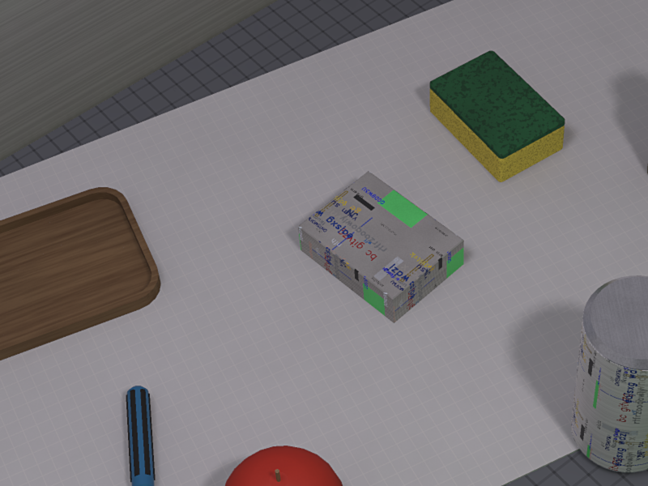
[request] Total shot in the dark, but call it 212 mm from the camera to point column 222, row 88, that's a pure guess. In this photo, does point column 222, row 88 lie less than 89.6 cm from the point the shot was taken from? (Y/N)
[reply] N
